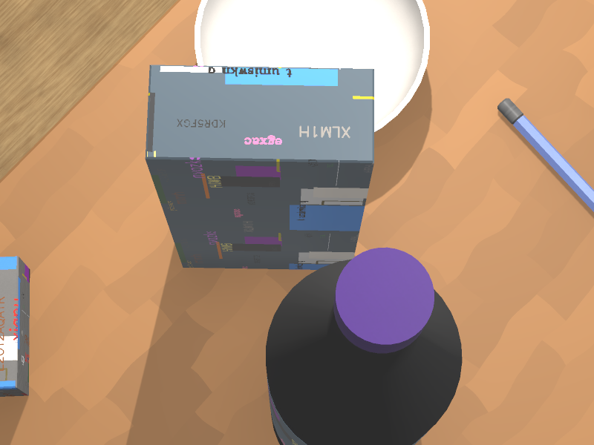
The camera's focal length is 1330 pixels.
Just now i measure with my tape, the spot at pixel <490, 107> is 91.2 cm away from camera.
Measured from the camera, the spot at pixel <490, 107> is 91.2 cm away.
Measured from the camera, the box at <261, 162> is 65 cm away.
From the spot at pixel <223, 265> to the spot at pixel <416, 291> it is 38.4 cm.
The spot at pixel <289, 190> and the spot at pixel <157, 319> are 21.3 cm apart.
